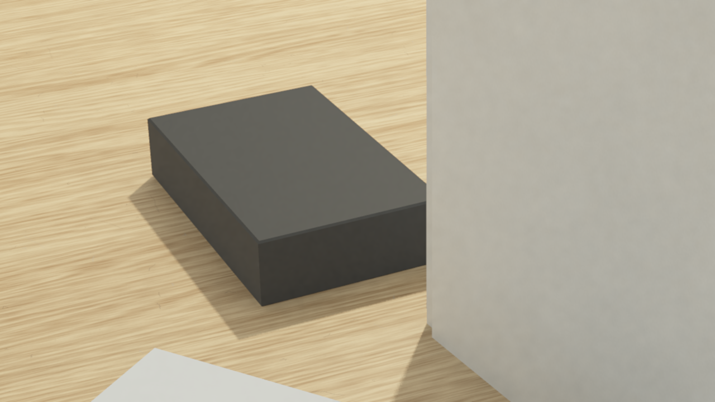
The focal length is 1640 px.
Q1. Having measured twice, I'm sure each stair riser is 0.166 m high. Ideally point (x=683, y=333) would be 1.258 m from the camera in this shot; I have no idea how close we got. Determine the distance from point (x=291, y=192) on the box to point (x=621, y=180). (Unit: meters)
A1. I get 0.188 m.

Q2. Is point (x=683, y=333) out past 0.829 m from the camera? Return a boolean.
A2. False

